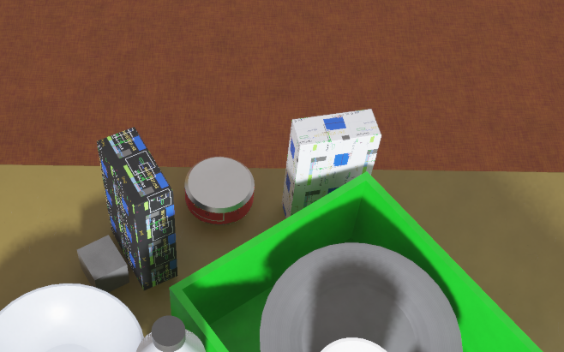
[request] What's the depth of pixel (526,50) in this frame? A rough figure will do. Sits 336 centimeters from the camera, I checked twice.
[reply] 336 centimeters
